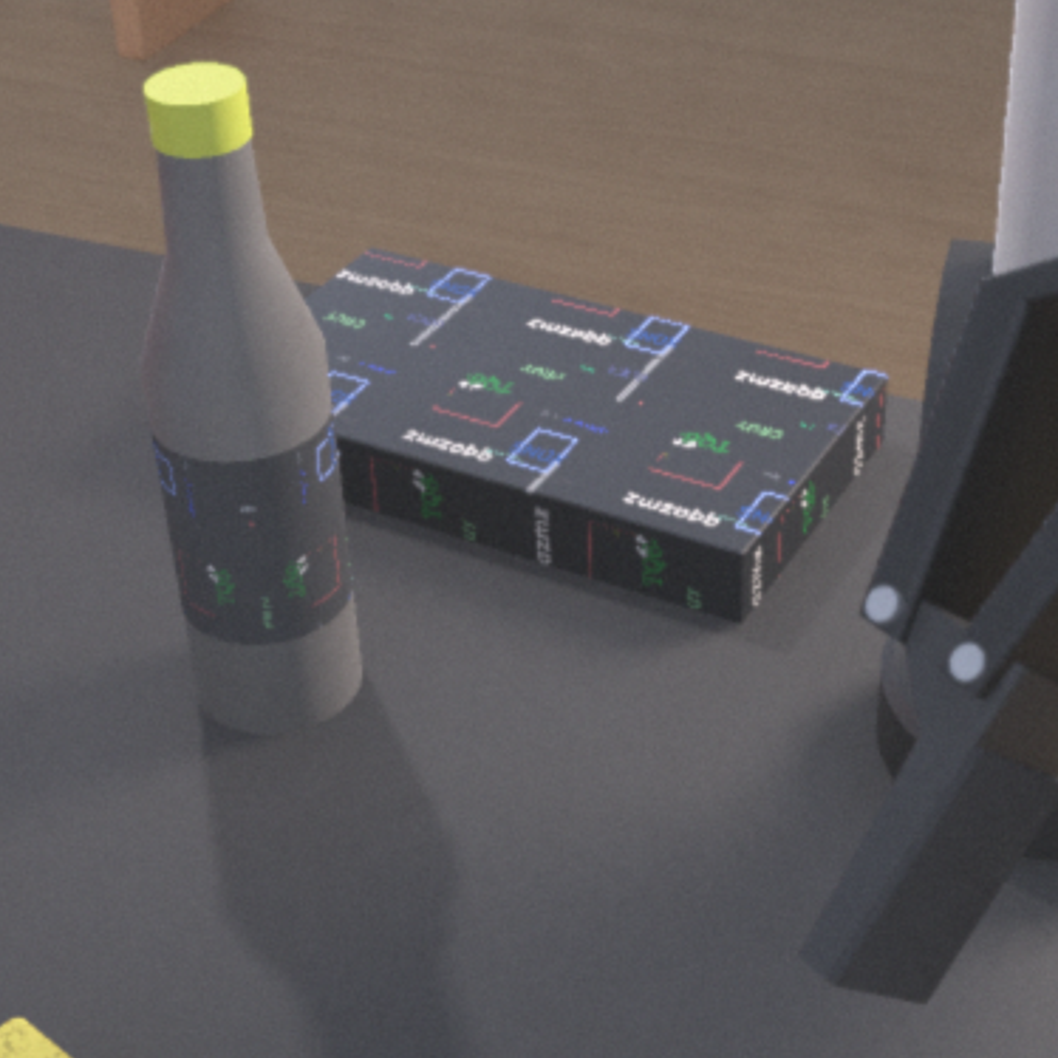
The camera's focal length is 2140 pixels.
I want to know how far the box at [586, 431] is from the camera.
approx. 84.3 cm
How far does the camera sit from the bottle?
approx. 67.8 cm
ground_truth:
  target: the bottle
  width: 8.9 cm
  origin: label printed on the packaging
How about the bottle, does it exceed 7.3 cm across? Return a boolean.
true
